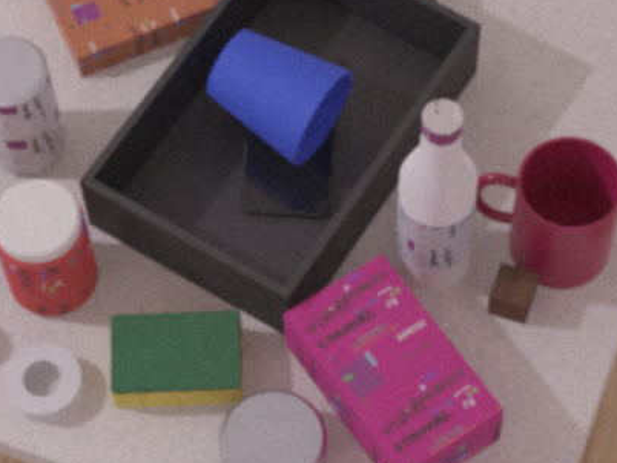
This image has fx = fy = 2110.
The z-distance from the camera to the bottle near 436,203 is 1.61 m.
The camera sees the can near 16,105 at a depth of 1.69 m.
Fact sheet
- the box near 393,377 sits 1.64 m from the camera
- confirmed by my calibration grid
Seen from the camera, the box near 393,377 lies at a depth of 1.64 m.
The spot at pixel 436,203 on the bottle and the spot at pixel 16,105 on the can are 0.35 m apart.
